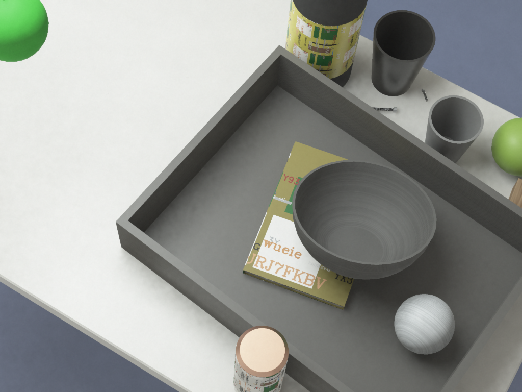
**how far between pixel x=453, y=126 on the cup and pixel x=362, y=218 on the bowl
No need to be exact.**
I'd say 17 centimeters.

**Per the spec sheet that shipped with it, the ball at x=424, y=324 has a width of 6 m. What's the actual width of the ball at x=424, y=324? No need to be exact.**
That 6 m doesn't fit this picture. I'd estimate 6 centimeters.

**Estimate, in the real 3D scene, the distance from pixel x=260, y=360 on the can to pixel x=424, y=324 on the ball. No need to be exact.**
I'd say 20 centimeters.

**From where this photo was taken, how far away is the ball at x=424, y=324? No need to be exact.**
Maybe 109 centimeters.

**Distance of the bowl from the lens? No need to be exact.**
Approximately 120 centimeters.

